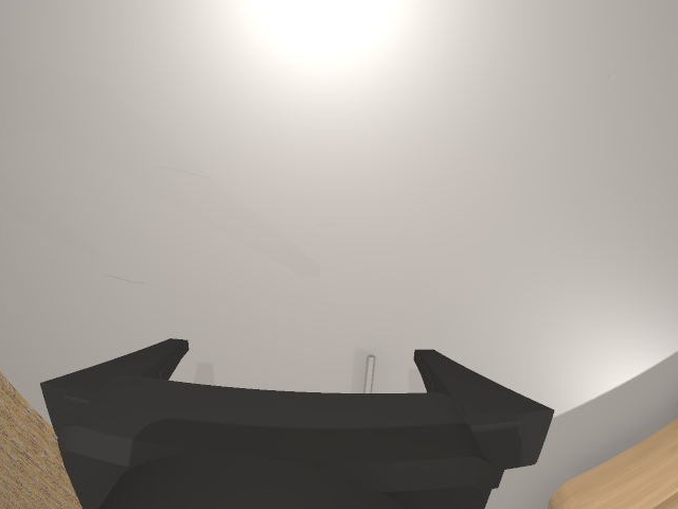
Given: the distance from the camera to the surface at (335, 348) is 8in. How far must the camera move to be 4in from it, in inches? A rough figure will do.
4in
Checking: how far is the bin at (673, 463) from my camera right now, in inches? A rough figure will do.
7in
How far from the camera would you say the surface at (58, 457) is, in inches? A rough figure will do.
58in
